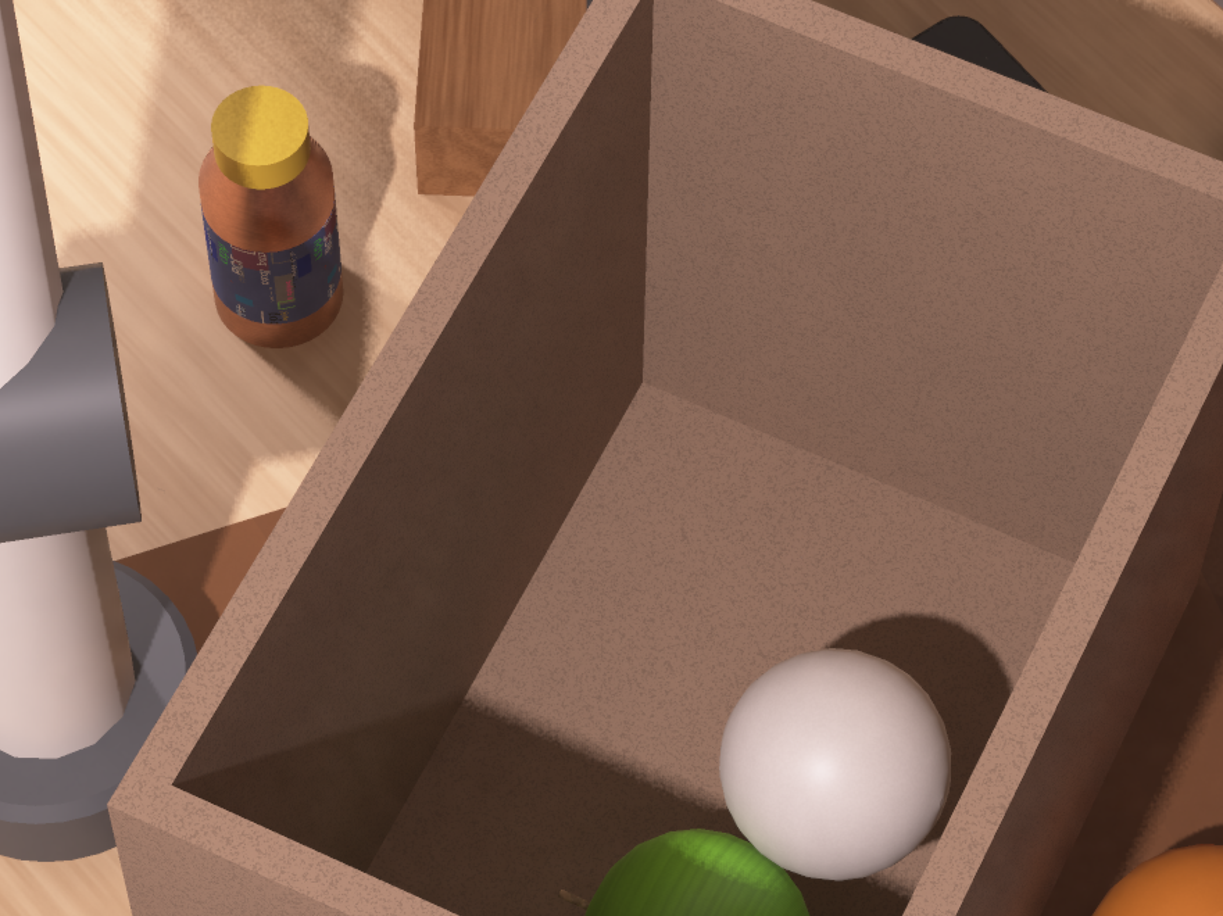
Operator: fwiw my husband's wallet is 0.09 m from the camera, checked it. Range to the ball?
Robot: approximately 1.156 m
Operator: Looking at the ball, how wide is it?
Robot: approximately 0.065 m
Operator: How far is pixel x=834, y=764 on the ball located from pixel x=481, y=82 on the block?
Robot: approximately 0.304 m
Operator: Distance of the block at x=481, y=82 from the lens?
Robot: approximately 1.349 m
